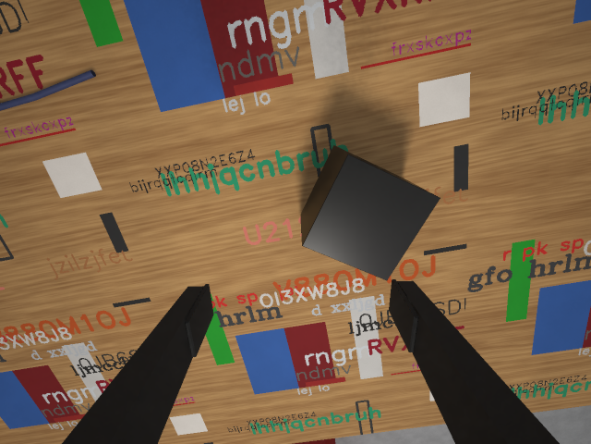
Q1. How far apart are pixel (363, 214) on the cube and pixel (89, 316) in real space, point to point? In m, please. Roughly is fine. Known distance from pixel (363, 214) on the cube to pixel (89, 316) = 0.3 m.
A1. No need to estimate: it's 0.3 m.

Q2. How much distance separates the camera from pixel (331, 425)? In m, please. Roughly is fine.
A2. It's 0.35 m away.

